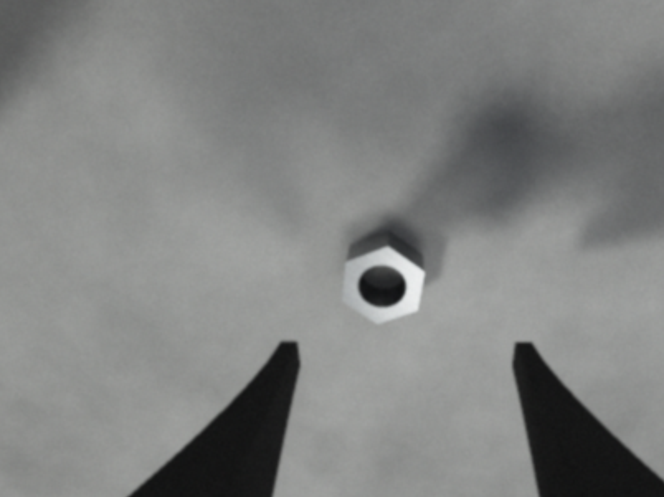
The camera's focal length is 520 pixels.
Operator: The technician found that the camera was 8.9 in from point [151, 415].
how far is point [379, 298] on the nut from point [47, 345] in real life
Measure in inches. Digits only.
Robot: 5.2
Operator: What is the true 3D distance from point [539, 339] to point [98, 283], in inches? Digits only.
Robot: 6.5
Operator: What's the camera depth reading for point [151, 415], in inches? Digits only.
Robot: 8.9
